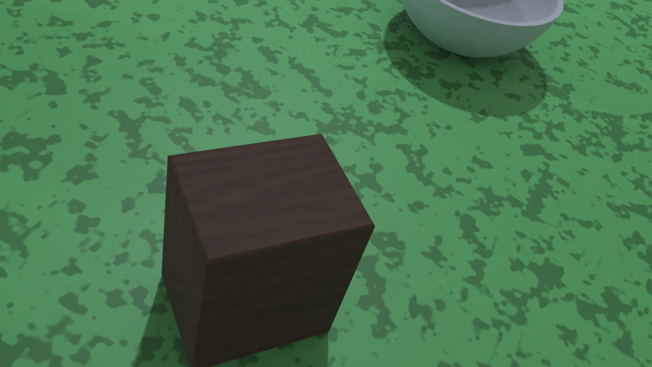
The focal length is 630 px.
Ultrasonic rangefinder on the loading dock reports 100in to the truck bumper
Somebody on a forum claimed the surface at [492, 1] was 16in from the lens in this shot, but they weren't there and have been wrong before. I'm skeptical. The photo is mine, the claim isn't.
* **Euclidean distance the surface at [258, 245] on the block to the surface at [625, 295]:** 6in.
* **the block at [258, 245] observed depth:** 6in.
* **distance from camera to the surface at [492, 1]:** 14in.
